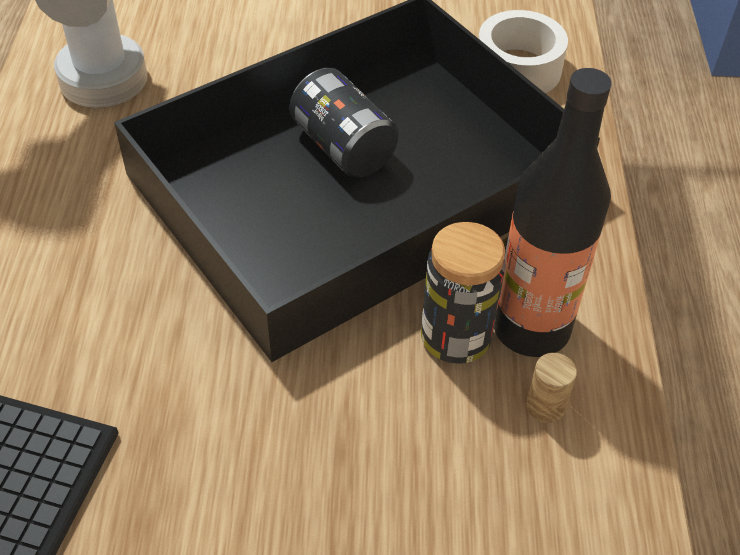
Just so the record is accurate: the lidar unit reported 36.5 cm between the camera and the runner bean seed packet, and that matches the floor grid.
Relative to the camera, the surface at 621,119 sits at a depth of 230.3 cm.
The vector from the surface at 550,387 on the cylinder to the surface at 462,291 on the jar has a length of 11.2 cm.
